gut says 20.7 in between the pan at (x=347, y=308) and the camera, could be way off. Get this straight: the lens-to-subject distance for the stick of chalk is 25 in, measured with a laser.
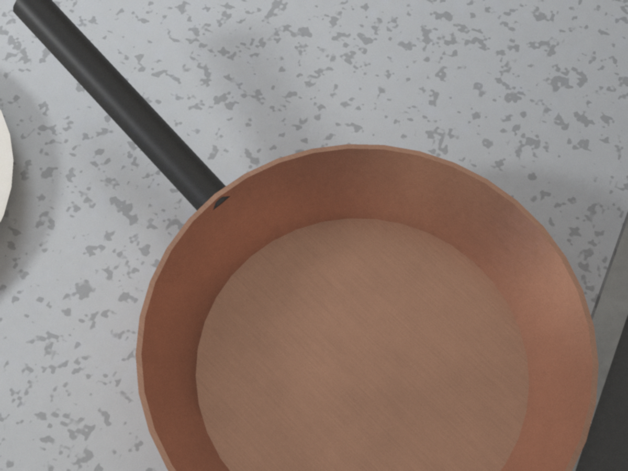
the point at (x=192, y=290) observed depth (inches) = 21.2
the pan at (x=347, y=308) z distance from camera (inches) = 21.8
